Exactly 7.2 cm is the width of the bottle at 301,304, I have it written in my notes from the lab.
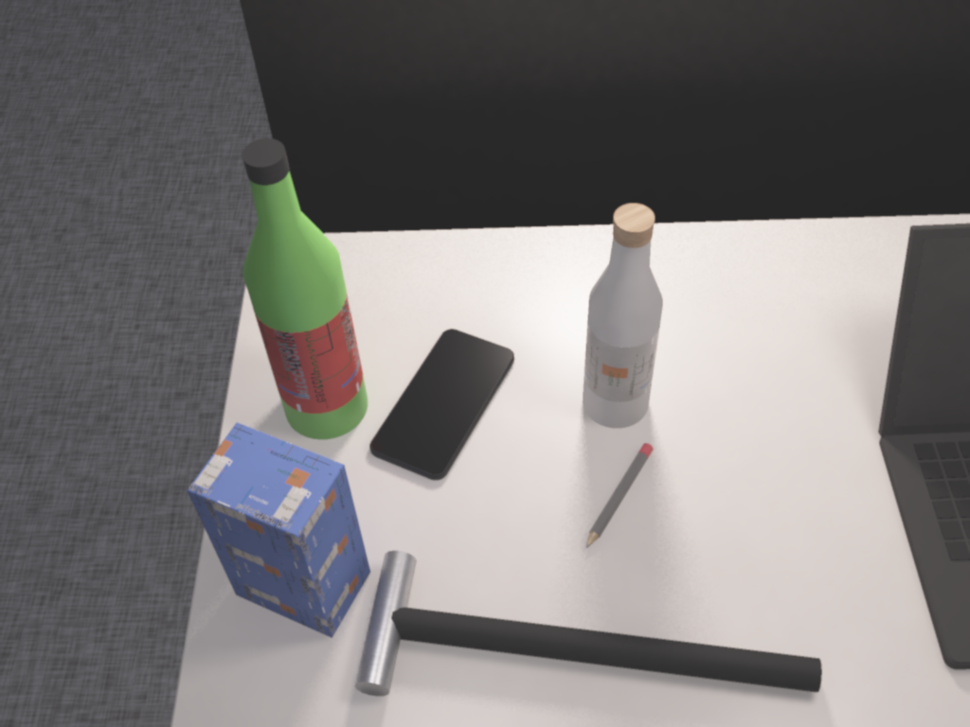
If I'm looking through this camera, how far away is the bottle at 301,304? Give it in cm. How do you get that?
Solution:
True size = 7.2 cm (given)
Opposite edges: (250, 298), (343, 279)
Apparent size = √((343 − 250)² + (298 − 279)²) = 95 px
Focal length ≈ 1100 px
Depth = focal length × true size / apparent size = 1100 × 7.2 / 95 = 83.4 cm
